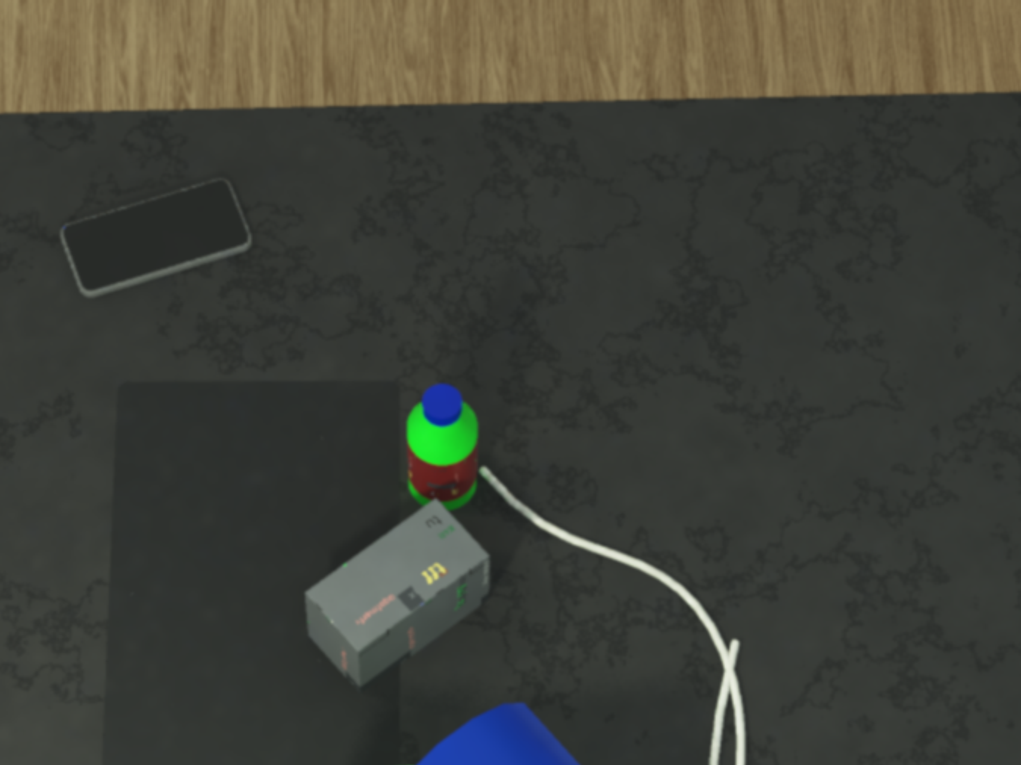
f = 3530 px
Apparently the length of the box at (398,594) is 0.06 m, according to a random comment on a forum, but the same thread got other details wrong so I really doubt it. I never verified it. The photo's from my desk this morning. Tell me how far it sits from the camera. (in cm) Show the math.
Actual size ≈ 14.2 cm
Endpoints: (322, 650), (473, 539)
Size in the image = √((473 - 322)² + (650 - 539)²) = 187 px
Distance = focal length · actual size / size in the image = 3530 · 14.2 / 187 = 268.1 cm
